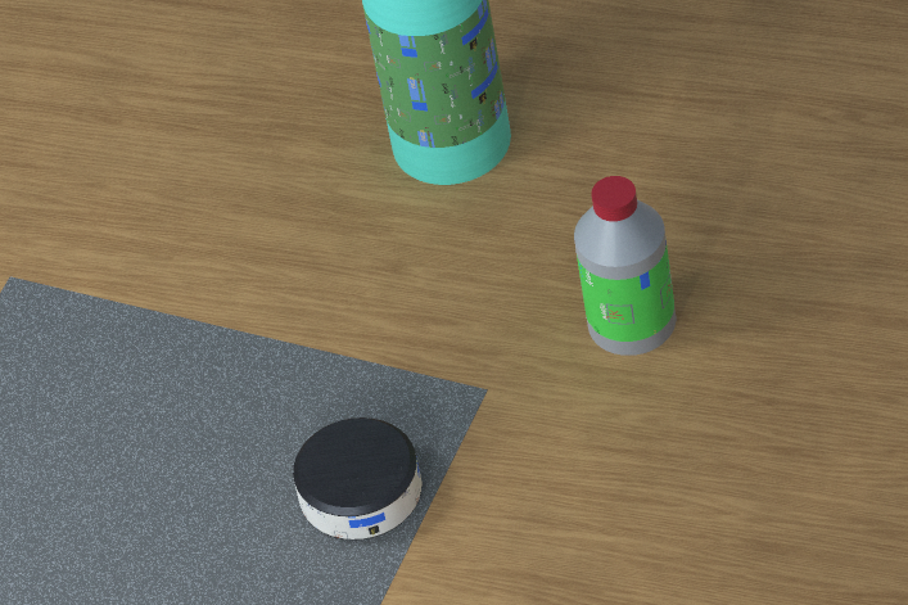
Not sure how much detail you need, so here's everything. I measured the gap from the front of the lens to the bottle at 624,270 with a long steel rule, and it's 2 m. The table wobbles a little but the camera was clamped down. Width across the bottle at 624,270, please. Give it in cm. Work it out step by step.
Distance from the camera = 200.0 cm (from the question)
Edges: (580, 271), (668, 259)
Size in the image = √((668 − 580)² + (271 − 259)²) = 89 px
Focal length ≈ 3940 px
True size = distance from the camera × size in the image ÷ focal length = 200.0 × 89 ÷ 3940 = 4.5 cm
